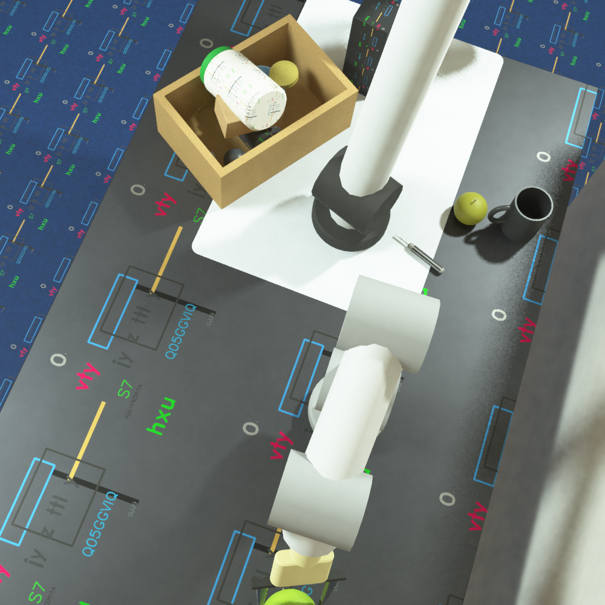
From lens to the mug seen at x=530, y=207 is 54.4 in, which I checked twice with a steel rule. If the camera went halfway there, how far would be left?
27.2 in

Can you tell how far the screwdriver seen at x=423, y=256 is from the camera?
53.1 in

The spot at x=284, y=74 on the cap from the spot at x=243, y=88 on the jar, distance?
5.1 in

